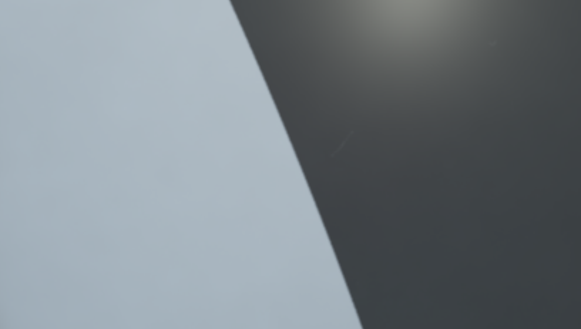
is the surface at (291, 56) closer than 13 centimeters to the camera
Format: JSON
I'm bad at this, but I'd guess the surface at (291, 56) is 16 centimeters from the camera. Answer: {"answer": false}
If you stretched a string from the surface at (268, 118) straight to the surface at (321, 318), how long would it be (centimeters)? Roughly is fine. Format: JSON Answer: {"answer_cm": 8}
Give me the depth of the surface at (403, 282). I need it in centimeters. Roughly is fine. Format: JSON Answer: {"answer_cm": 20}
